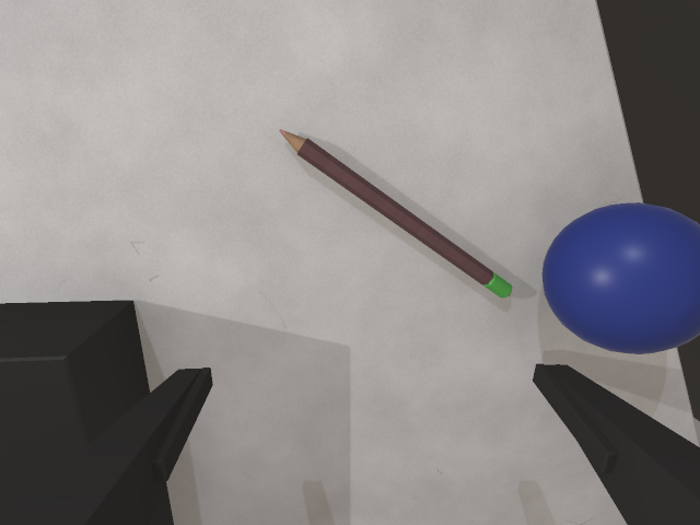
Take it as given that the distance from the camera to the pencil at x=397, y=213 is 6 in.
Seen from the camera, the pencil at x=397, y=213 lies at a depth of 6 in.
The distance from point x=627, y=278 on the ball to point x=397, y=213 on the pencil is 3 in.
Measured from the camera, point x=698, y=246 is 5 in away.
